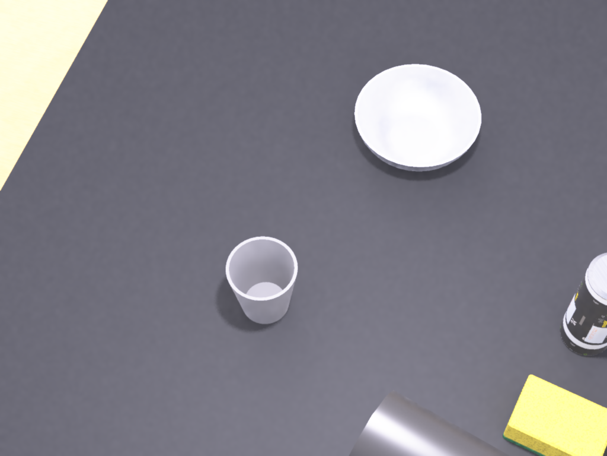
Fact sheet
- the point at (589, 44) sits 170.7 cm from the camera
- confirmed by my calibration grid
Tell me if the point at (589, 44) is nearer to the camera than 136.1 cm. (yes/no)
no
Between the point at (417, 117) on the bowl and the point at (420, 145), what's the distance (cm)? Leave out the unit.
5.5
